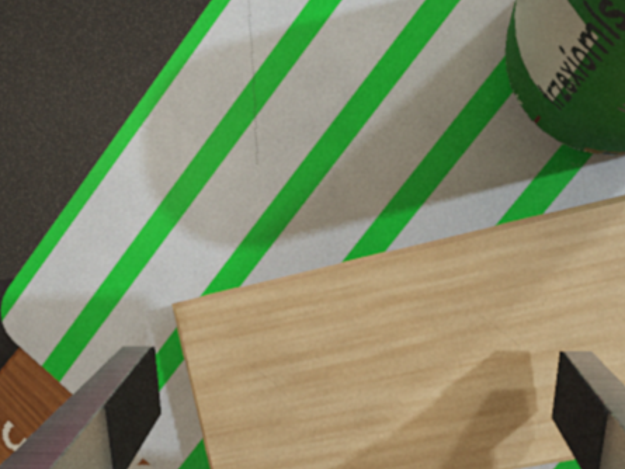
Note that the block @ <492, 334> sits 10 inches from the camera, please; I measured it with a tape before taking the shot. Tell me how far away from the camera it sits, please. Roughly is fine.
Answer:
10 inches
